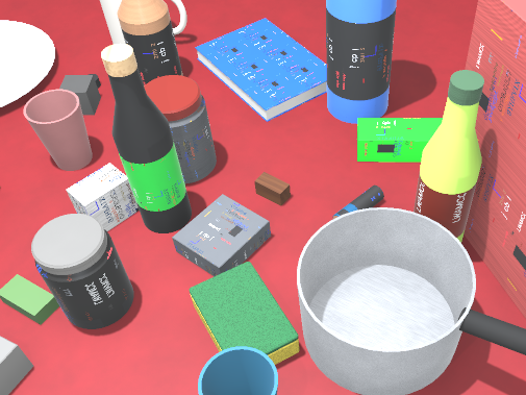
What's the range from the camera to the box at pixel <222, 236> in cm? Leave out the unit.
71.5
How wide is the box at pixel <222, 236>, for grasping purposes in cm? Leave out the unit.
9.1
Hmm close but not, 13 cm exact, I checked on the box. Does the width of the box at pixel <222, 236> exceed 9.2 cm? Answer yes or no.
Yes
